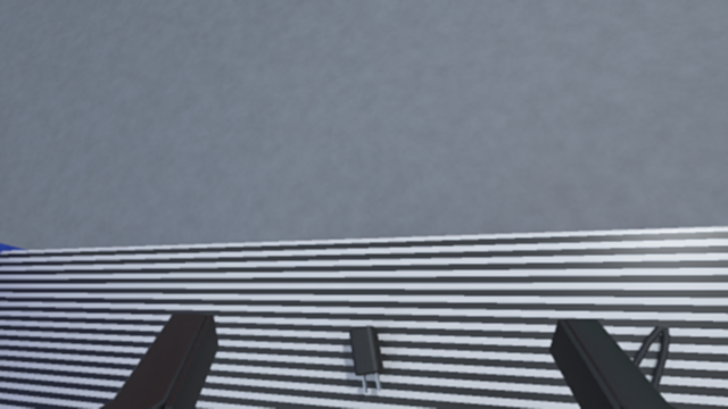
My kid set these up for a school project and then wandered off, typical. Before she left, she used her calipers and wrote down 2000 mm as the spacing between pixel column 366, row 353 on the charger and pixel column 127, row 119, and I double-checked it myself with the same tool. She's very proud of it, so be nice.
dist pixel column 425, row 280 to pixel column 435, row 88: 1230 mm
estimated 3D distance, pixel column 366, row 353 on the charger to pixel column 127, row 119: 2000 mm
